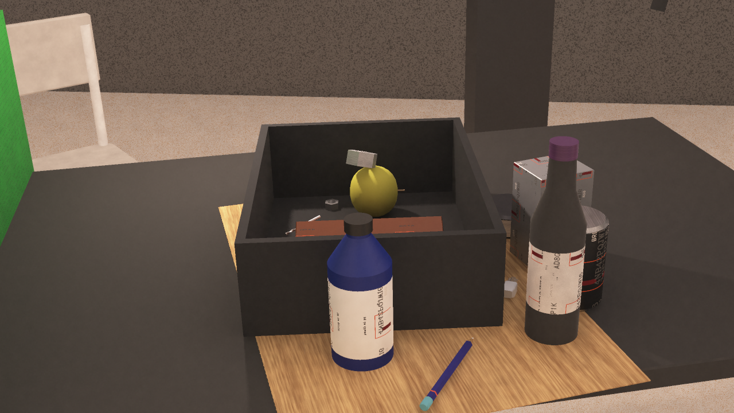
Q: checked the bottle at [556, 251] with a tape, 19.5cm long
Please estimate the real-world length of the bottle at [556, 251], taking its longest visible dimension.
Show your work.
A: Actual size = 19.5 cm (as stated)
There's nothing to calculate: the length is 19.5 cm.
